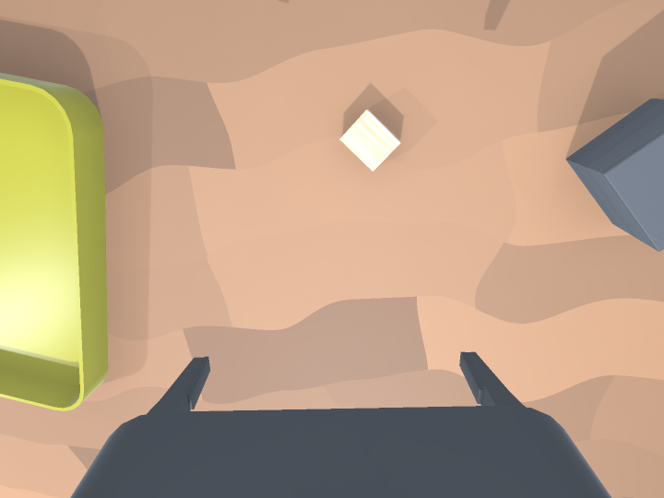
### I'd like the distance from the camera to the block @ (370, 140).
~0.242 m.

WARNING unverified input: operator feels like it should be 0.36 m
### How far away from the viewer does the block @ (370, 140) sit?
~0.242 m.

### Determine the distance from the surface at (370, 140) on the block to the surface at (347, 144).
~0.013 m.

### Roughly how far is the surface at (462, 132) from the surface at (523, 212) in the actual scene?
~0.061 m.

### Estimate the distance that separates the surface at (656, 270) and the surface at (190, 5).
~0.311 m.

